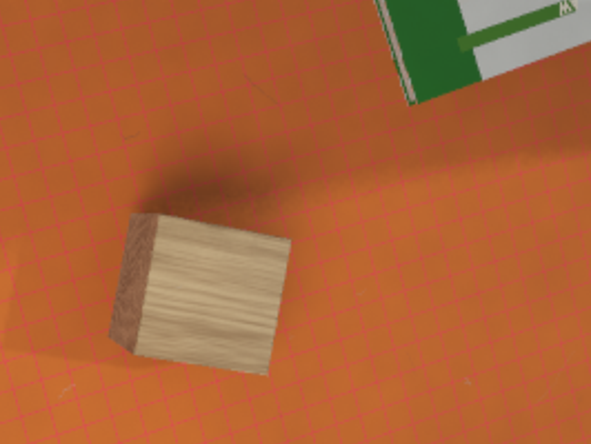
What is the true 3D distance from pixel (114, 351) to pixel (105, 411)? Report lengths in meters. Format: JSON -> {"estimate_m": 0.026}
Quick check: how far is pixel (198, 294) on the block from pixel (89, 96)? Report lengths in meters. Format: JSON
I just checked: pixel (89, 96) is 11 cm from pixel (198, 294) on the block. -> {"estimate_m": 0.11}
